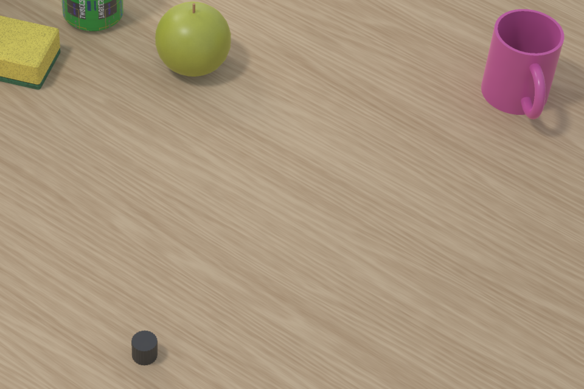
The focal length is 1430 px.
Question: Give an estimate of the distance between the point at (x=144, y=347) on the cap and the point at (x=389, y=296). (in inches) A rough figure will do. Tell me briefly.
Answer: Around 9 inches, point to point.

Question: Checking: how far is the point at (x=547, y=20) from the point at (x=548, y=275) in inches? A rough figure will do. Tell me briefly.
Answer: Approximately 10 inches.

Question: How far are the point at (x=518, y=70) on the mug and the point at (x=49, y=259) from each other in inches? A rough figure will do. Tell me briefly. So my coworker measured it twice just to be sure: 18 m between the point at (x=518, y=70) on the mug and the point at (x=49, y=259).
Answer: That 18 m doesn't fit this picture. I'd estimate 18 inches.

